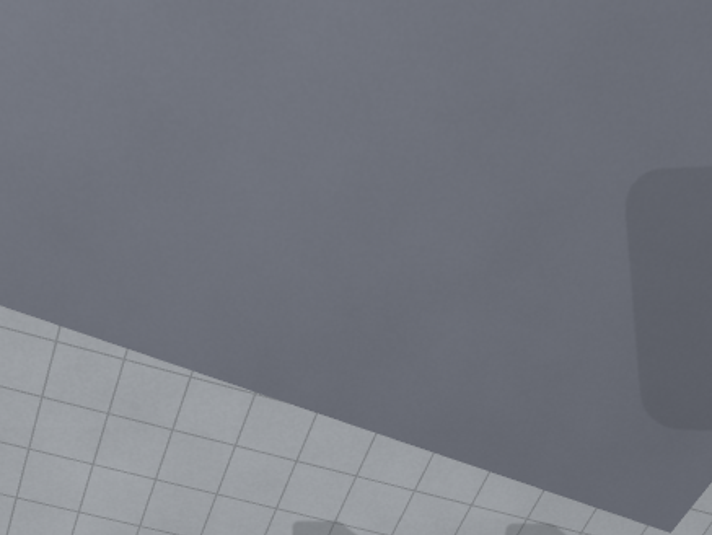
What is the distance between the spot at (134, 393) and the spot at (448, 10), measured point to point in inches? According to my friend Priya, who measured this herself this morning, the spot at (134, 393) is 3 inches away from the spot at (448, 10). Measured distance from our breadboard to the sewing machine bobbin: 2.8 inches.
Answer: 3 inches
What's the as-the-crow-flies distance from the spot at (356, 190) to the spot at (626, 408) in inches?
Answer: ~2.4 inches
